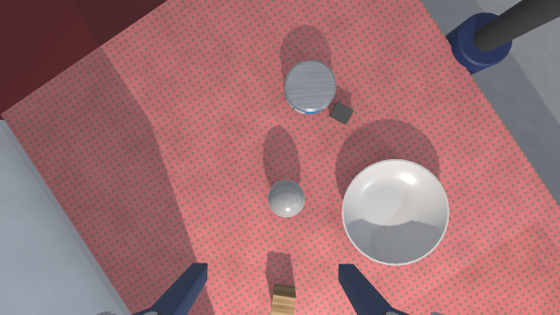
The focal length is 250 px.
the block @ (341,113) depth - 425 mm.
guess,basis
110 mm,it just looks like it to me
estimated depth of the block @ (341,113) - 425 mm.
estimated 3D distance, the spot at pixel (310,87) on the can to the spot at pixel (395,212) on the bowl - 259 mm.
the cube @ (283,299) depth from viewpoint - 407 mm.
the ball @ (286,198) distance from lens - 383 mm.
